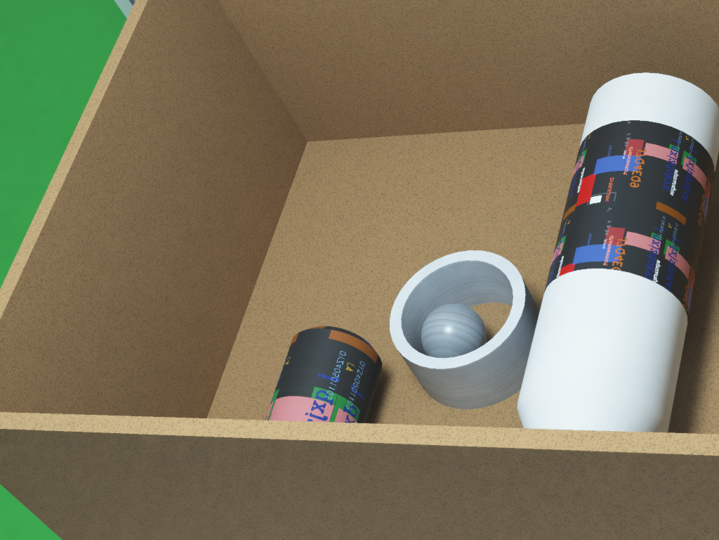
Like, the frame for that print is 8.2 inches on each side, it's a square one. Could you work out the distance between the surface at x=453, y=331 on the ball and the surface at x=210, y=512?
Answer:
8.5 inches
